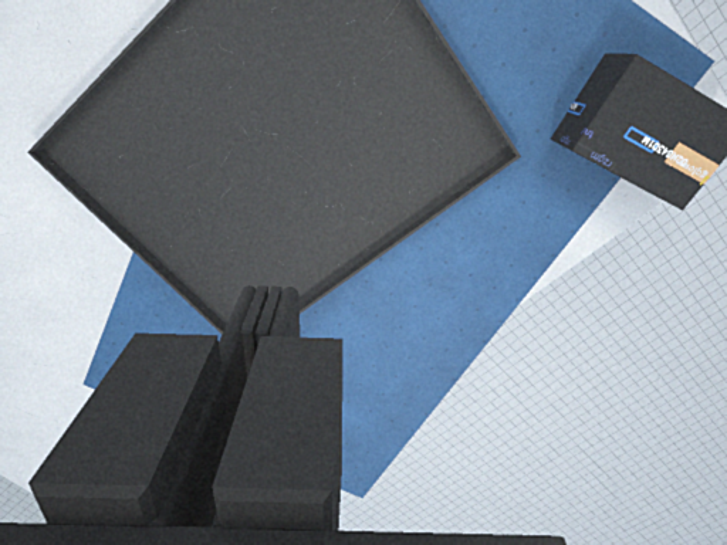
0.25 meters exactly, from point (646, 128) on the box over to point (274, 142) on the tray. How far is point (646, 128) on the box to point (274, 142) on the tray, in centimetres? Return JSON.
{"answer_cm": 25}
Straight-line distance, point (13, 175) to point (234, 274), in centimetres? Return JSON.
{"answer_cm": 18.4}
